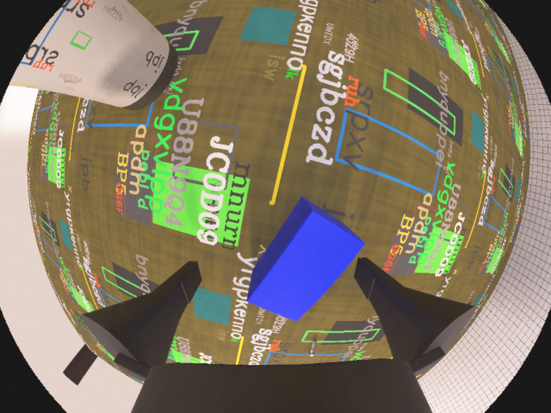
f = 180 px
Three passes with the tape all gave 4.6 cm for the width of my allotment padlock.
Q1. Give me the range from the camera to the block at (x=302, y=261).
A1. about 9 cm

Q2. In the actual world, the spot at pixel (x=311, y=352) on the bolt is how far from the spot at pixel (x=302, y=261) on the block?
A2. about 14.9 cm

